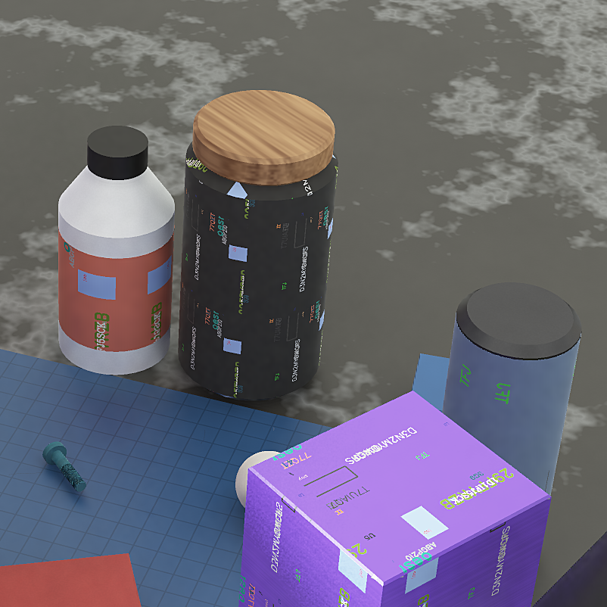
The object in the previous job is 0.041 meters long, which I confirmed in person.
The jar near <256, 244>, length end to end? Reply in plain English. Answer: Around 0.156 meters long.
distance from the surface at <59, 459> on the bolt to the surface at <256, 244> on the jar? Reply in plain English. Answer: It's about 0.14 meters.
